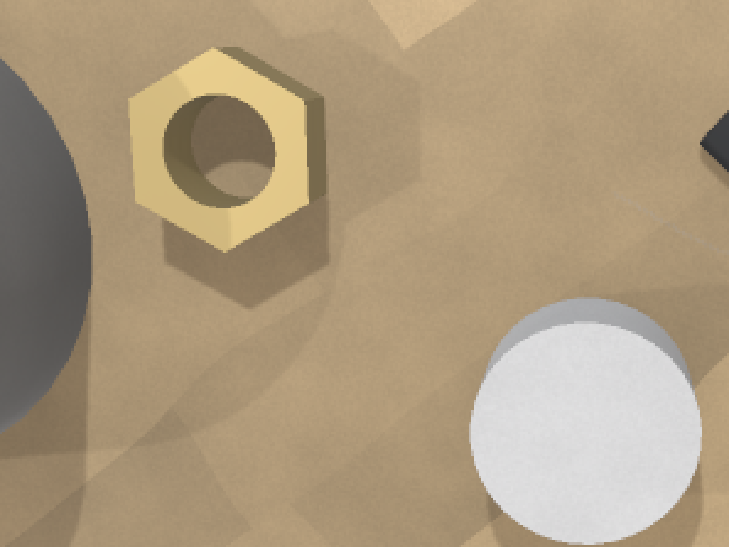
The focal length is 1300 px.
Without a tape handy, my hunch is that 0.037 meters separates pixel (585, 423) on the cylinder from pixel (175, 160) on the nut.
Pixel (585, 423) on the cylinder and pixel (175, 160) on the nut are 0.091 meters apart.
